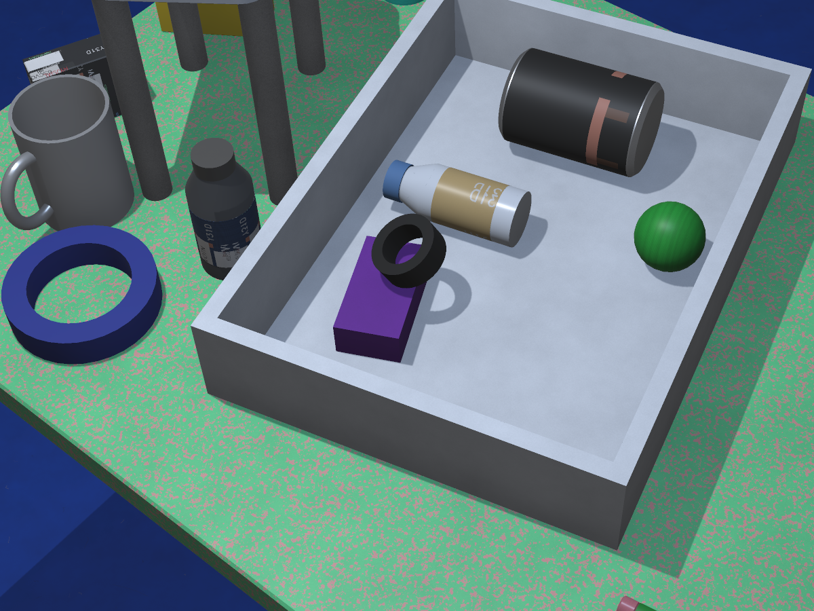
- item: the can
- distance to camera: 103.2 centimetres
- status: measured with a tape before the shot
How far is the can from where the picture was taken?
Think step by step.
Depth ~ 103.2 cm (from the question)
Answer: 103.2 cm
